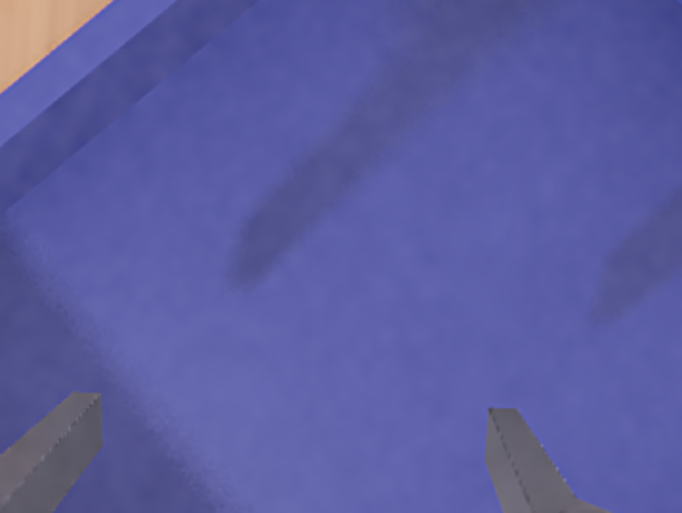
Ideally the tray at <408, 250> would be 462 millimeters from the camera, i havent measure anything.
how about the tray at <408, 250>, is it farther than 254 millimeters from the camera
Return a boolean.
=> False
